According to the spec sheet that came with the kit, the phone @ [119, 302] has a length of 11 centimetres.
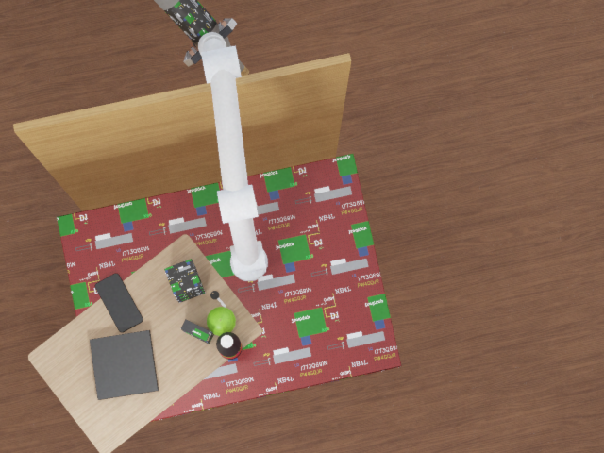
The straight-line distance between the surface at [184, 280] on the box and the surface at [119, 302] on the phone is 19 centimetres.
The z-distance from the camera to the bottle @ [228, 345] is 286 centimetres.
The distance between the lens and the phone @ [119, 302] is 304 centimetres.
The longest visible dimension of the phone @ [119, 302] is 11 centimetres.
